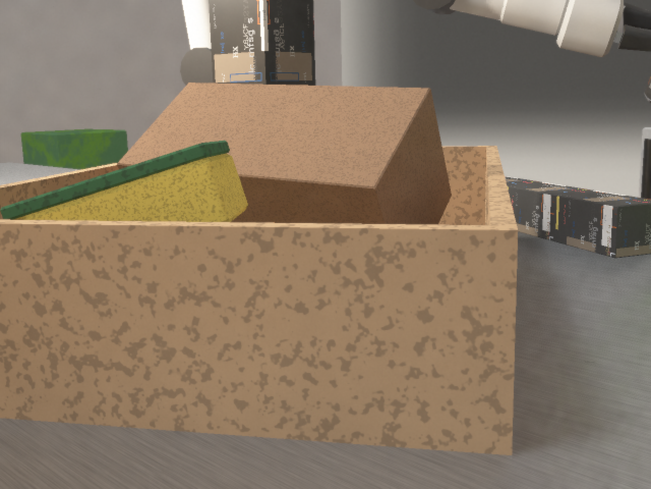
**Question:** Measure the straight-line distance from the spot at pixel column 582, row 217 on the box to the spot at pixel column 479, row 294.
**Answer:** 34.9 cm

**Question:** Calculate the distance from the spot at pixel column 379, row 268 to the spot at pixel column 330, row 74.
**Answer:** 559.9 cm

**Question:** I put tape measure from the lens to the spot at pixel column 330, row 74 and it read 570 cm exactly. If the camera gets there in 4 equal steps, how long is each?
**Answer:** 142.5 cm

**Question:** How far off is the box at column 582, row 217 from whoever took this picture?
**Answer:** 55.3 cm

